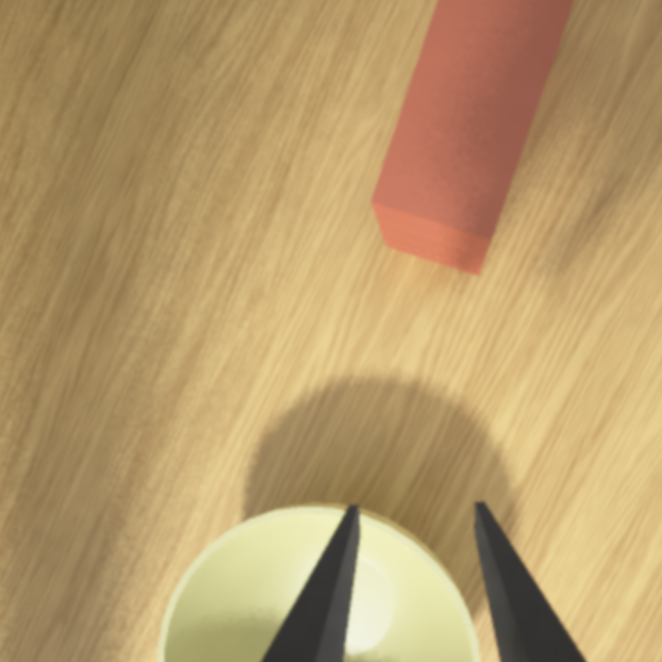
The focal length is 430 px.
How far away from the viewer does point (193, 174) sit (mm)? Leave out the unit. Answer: 285
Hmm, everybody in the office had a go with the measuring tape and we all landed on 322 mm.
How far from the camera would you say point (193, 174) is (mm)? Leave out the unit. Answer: 322
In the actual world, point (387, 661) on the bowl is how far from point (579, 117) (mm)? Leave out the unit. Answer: 353
